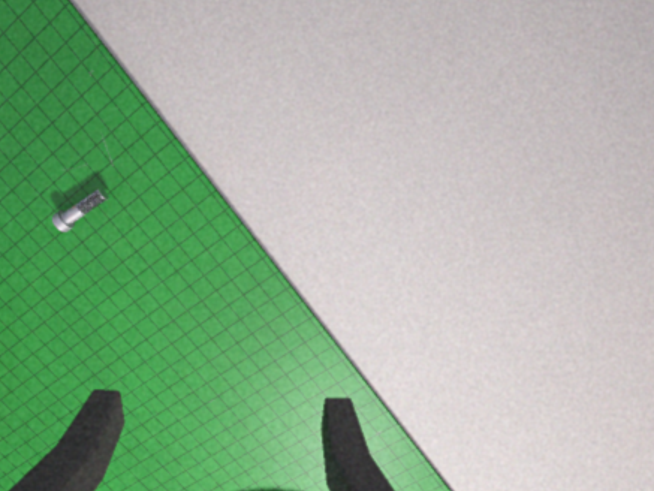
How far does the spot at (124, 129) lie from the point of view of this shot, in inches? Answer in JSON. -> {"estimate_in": 7.8}
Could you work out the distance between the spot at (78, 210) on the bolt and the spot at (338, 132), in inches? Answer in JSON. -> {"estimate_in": 4.7}
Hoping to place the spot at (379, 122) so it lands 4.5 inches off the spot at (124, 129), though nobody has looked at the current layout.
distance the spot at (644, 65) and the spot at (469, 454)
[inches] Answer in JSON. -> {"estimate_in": 7.6}
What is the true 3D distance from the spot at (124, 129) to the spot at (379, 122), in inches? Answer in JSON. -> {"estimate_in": 4.3}
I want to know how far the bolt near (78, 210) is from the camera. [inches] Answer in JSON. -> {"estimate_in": 7.9}
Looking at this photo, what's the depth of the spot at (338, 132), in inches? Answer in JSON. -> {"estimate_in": 8}
